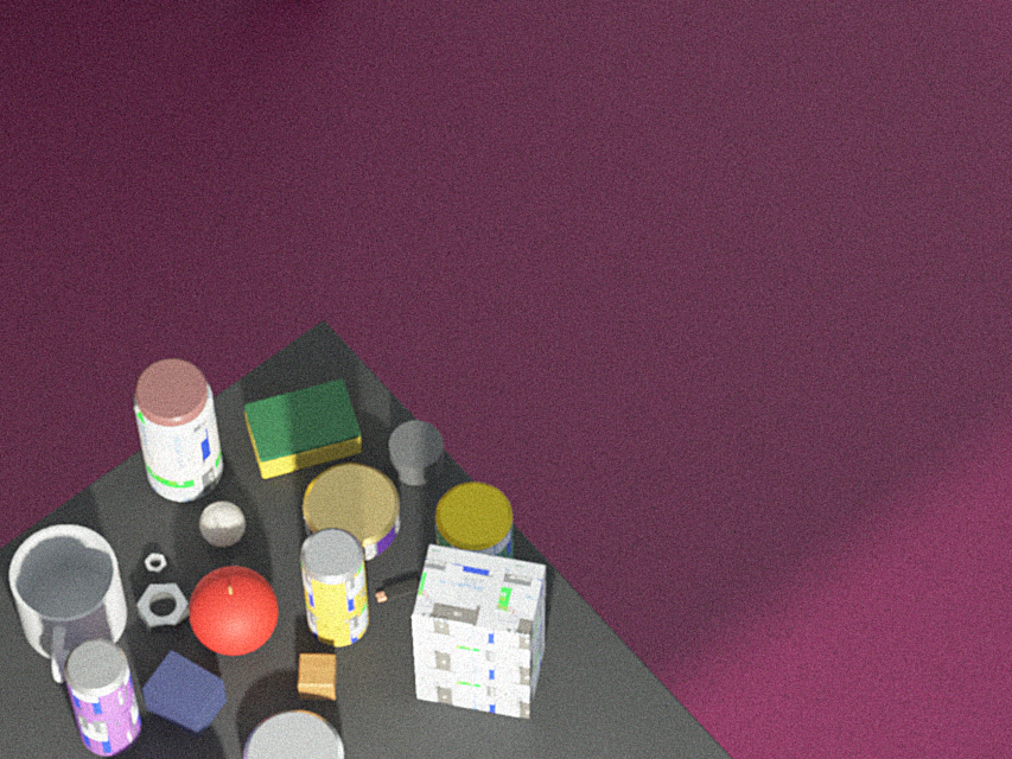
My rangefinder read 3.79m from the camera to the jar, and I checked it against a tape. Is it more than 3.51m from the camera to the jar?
yes
